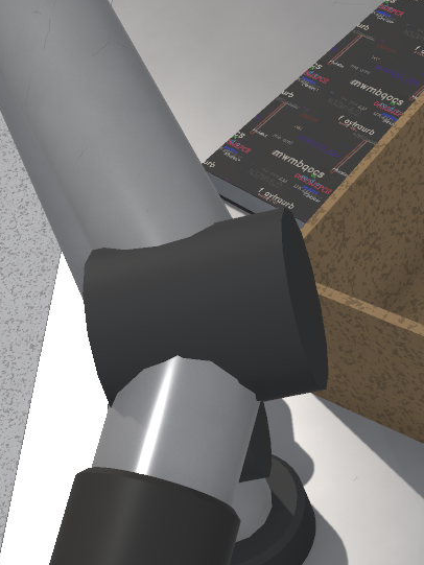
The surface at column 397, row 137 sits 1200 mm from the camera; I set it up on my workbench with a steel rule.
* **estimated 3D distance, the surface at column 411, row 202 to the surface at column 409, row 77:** 185 mm
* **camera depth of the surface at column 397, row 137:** 1200 mm
